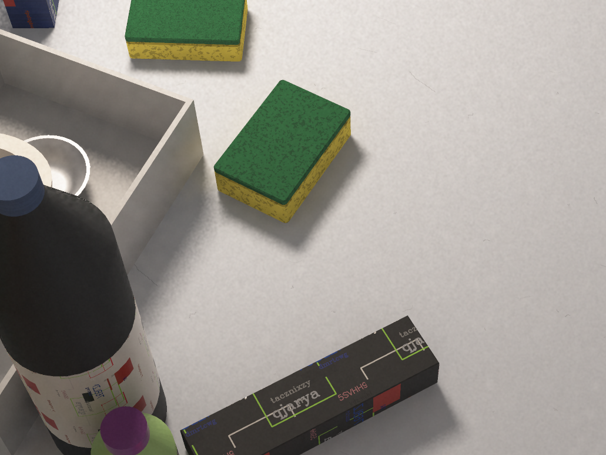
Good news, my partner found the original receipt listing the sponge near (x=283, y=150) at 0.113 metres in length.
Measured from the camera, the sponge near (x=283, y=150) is 1.049 metres away.
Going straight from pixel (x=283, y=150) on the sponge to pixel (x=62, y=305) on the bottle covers 0.345 metres.
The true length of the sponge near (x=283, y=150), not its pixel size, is 0.113 metres.
